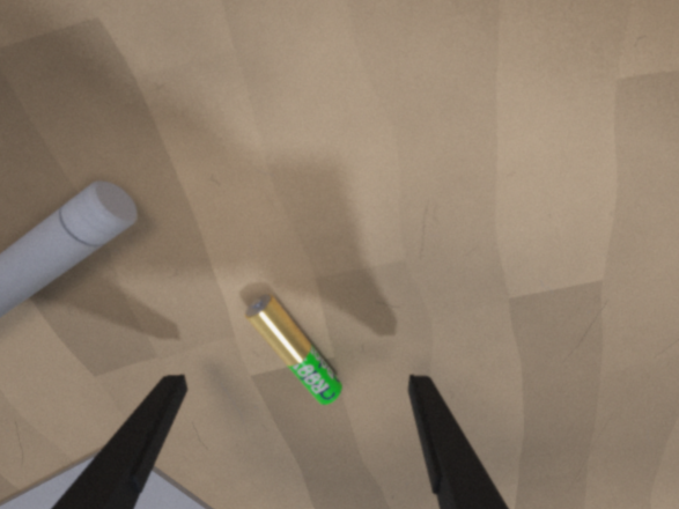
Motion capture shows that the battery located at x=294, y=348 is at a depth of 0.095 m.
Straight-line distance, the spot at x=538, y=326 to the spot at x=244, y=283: 0.083 m.
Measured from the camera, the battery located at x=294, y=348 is 0.095 m away.
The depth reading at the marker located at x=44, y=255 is 0.077 m.
